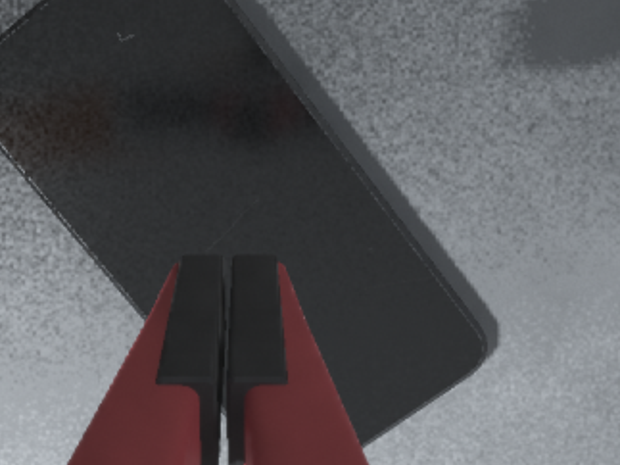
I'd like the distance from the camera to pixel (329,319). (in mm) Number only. 243
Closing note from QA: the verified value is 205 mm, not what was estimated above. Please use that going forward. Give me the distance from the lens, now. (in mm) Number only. 205
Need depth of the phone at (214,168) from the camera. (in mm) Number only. 194
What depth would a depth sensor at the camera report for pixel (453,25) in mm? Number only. 195
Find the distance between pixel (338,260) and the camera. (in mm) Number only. 201
